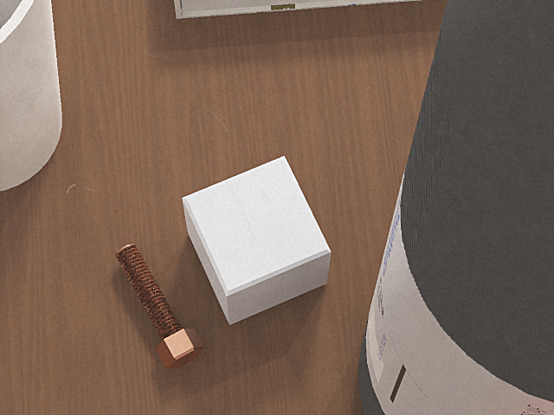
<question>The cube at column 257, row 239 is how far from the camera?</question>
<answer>433 mm</answer>
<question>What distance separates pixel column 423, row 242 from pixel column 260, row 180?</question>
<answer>162 mm</answer>
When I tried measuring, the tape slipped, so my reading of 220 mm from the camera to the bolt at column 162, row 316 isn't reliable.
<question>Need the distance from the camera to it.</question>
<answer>451 mm</answer>
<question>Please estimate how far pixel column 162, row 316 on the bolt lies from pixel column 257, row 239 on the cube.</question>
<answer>45 mm</answer>
